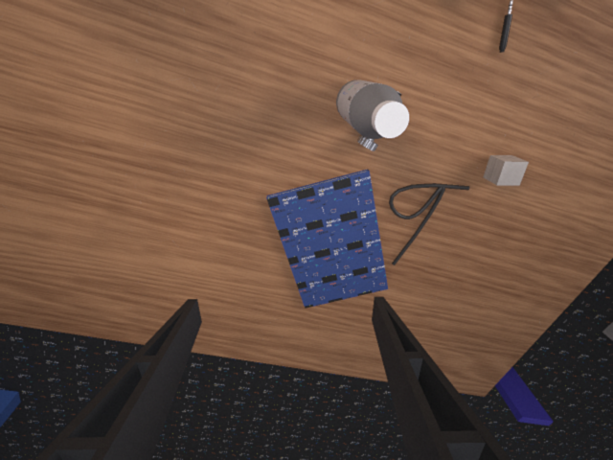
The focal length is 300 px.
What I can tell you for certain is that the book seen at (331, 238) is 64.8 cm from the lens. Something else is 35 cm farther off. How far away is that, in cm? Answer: 99.8 cm
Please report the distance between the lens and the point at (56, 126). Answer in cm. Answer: approximately 52.5 cm
